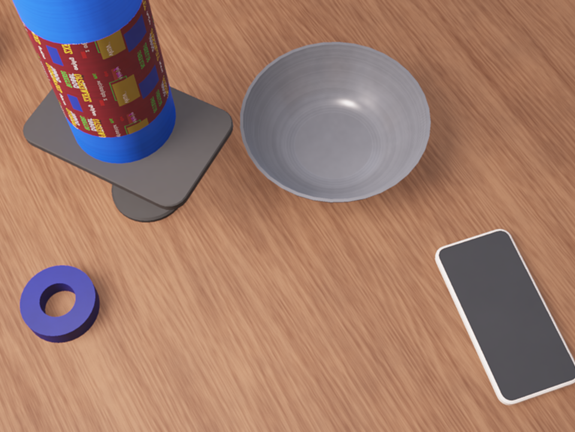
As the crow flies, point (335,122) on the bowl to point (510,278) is 9 in.
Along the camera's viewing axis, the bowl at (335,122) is 33.3 in out.
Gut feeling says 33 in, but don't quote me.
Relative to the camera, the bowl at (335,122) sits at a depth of 33.3 in.
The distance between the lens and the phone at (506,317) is 29.3 in.
